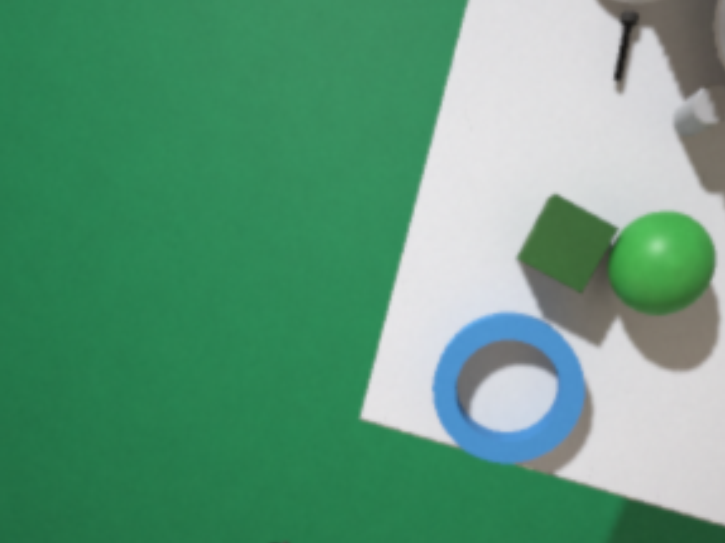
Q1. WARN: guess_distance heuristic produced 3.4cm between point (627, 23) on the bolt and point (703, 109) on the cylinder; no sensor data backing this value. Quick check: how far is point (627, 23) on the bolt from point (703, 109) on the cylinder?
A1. 7.8cm

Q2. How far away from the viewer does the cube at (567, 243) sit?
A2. 36.5cm

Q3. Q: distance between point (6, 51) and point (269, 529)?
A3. 119.7cm

